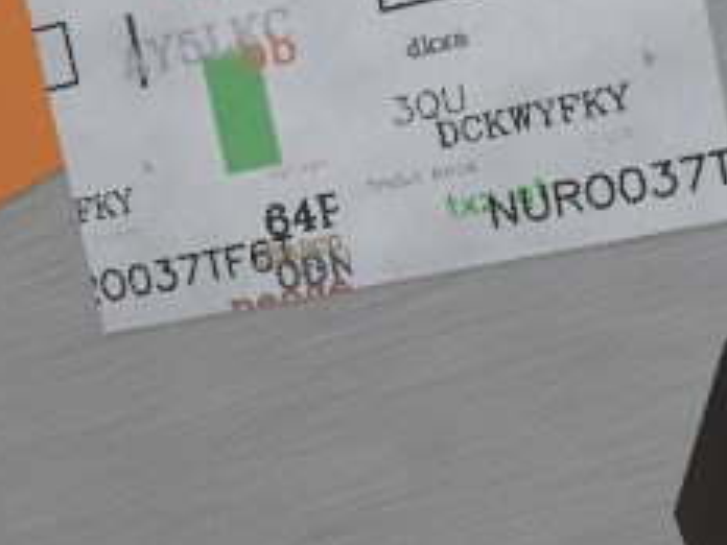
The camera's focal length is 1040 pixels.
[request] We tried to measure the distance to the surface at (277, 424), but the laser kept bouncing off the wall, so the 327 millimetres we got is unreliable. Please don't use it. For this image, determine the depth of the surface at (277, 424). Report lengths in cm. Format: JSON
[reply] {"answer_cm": 35.7}
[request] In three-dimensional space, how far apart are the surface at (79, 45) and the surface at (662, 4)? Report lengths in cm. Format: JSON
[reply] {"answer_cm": 18.6}
